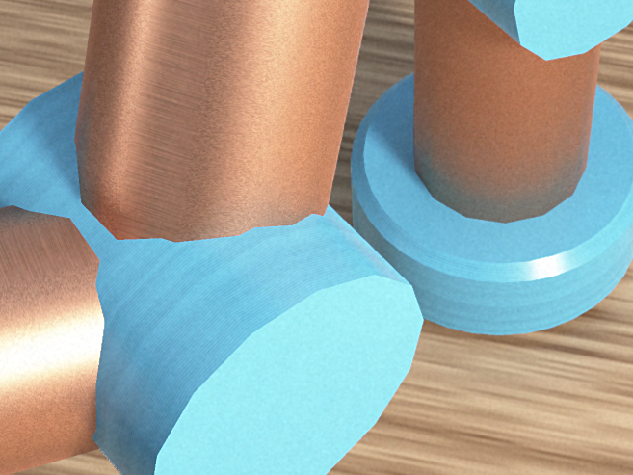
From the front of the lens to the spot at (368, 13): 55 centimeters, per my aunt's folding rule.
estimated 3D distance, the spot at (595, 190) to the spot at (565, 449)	6 centimeters
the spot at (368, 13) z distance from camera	55 centimeters
